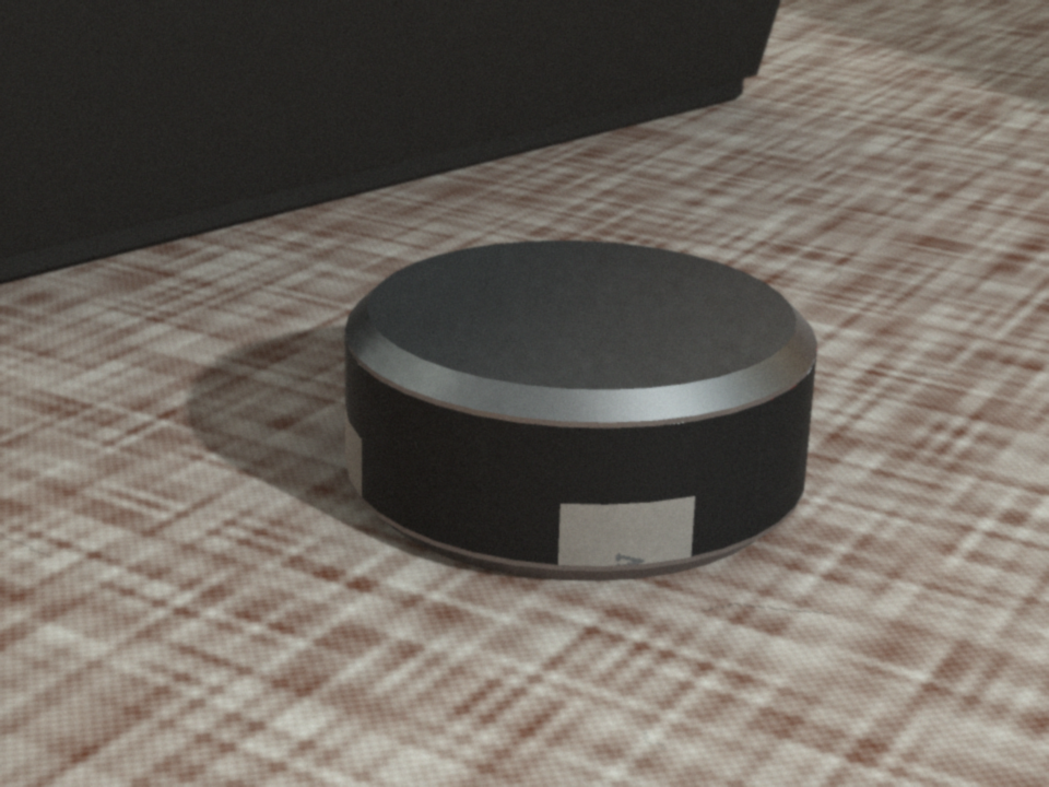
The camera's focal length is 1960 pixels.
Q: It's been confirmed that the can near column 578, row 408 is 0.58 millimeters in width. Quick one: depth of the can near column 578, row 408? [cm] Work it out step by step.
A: 0.58 millimeters can't be right, so I'll go by the picture.
True size ~ 8.2 cm
Edges: (345, 410), (811, 410)
Size in the image = 811 - 345 = 466 px
Distance from the camera = focal length * true size / size in the image = 1960 * 8.2 / 466 = 34.5 cm
